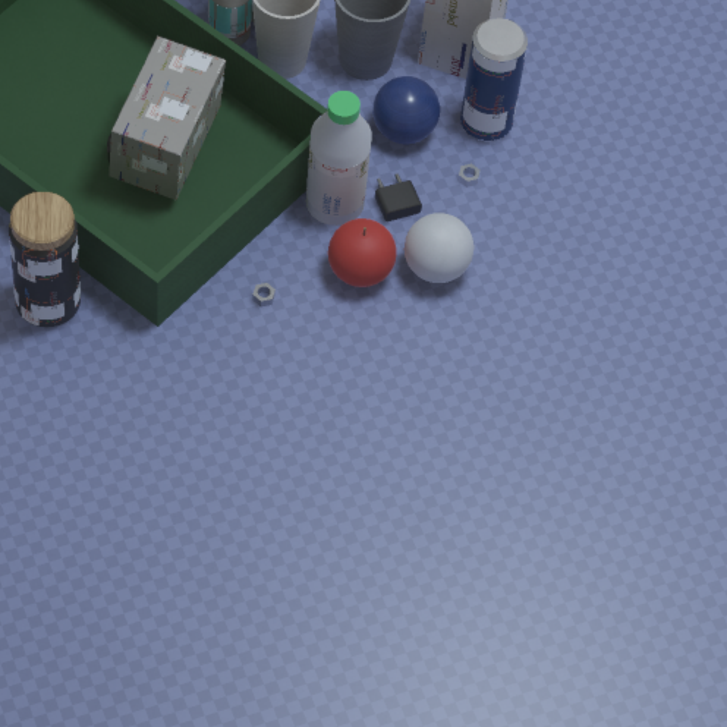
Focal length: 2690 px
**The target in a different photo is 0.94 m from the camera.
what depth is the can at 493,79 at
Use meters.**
2.61 m

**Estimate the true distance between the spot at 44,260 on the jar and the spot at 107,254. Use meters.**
0.09 m

